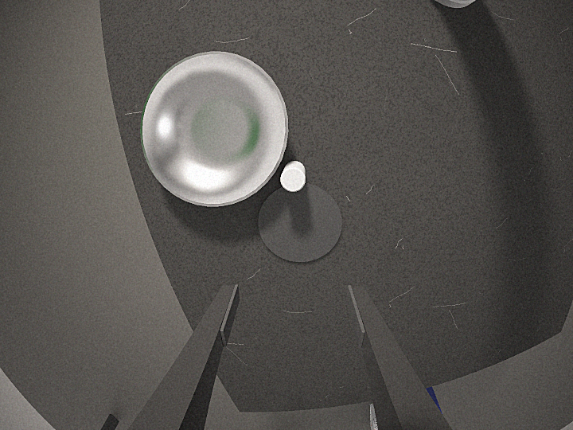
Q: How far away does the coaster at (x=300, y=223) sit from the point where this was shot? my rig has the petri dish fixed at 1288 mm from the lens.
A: 330 mm
